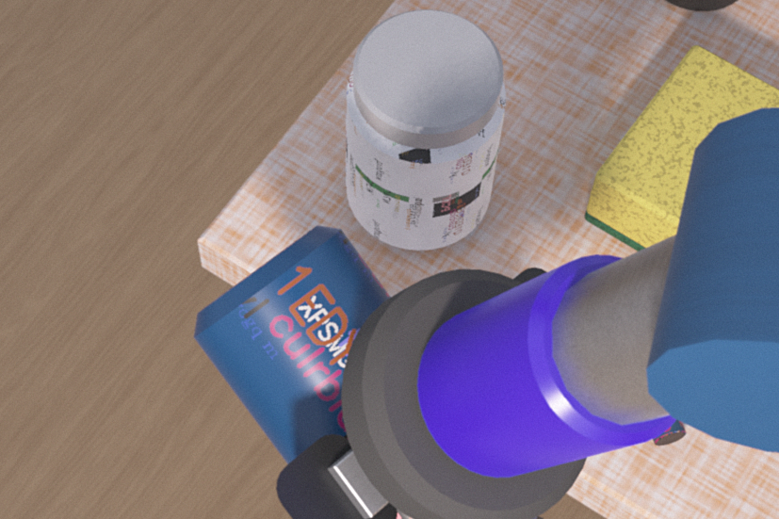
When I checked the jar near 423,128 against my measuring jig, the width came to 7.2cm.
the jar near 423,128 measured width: 7.2cm.
